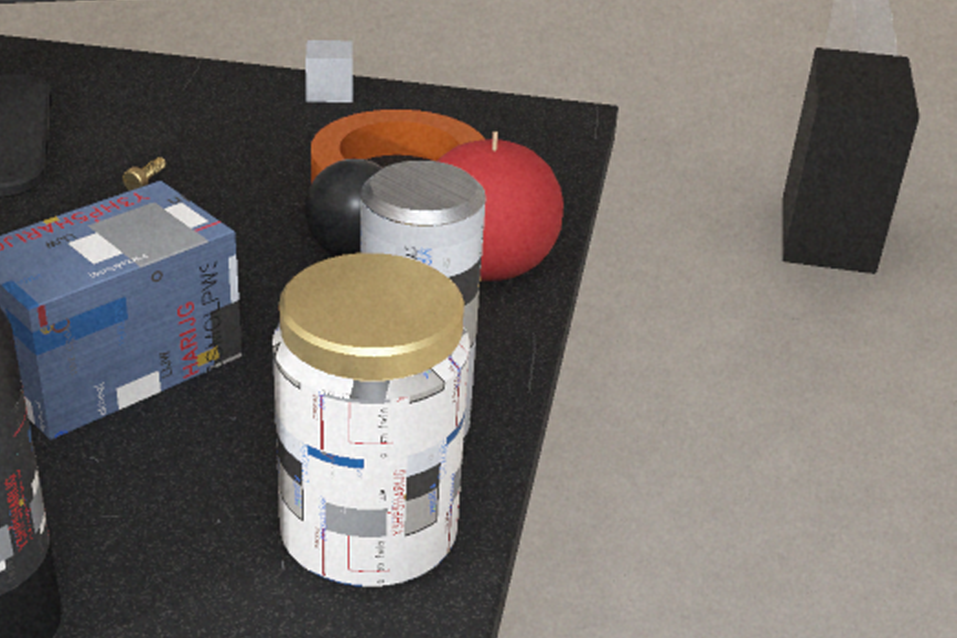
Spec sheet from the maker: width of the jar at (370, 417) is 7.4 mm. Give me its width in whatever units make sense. About 7.4 cm, going by the photo. Is 7.4 mm a typo?
